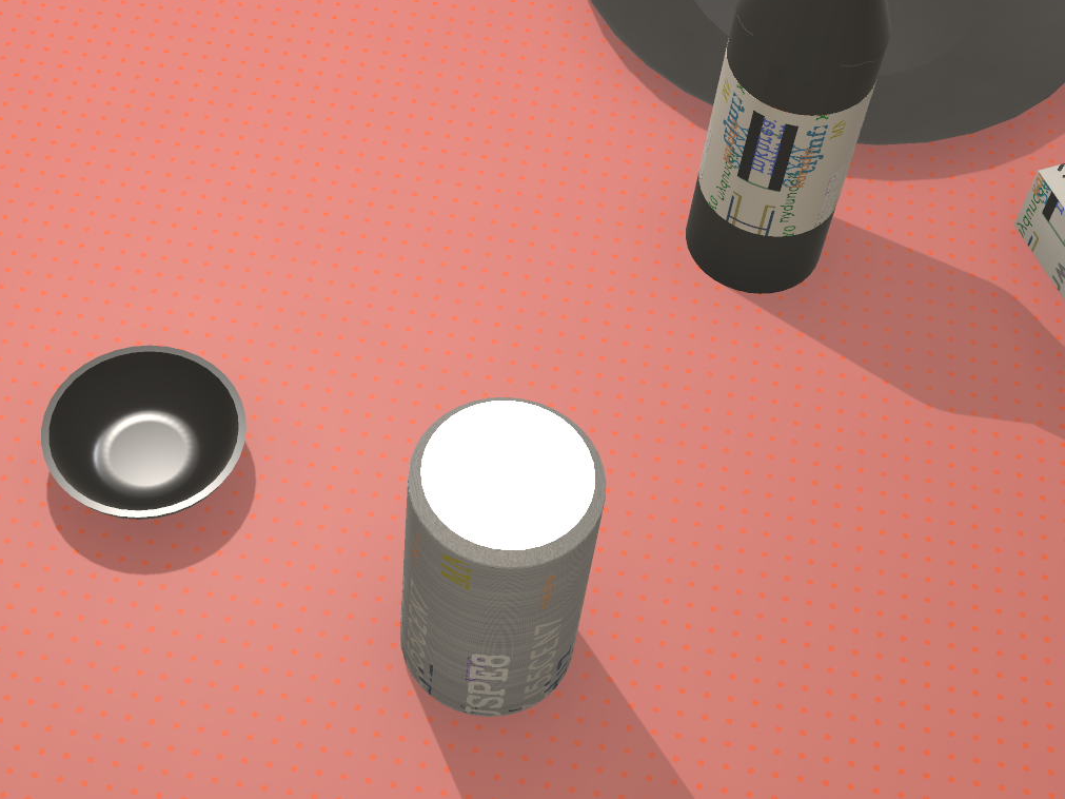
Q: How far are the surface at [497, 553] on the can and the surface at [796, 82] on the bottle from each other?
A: 23.1 centimeters.
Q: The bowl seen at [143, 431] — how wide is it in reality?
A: 7.9 centimeters.
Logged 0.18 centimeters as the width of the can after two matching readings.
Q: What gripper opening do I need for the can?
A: About 6.3 centimeters, going by the photo. Is 0.18 centimeters a typo?
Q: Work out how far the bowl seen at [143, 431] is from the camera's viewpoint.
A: 79.4 centimeters.
